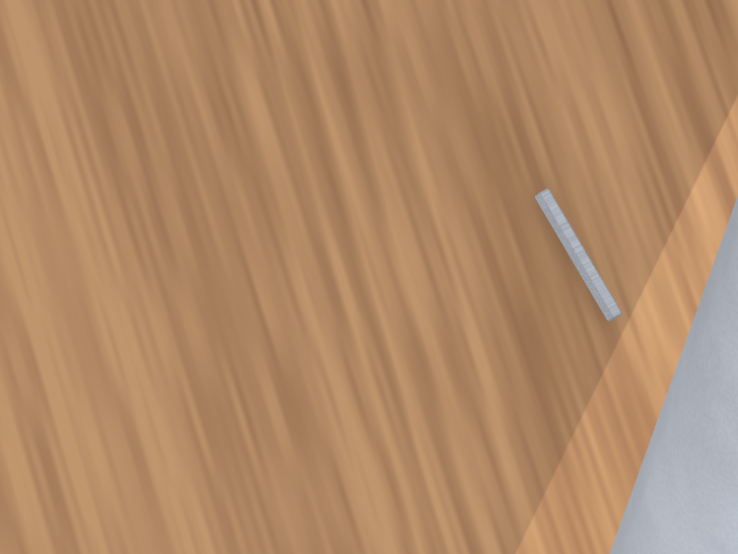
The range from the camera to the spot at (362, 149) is 0.89 m.
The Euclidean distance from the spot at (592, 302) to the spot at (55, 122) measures 0.154 m.
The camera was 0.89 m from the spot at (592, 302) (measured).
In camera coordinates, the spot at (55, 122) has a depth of 0.874 m.
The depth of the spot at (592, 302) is 0.89 m.
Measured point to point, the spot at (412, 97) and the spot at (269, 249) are 0.062 m apart.
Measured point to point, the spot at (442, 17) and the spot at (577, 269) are 0.081 m apart.
